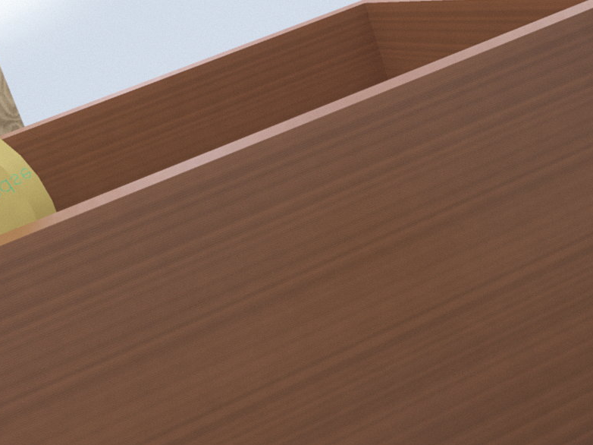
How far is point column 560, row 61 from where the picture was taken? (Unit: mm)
328 millimeters
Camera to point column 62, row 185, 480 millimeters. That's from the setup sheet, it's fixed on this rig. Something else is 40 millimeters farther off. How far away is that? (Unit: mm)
520 millimeters
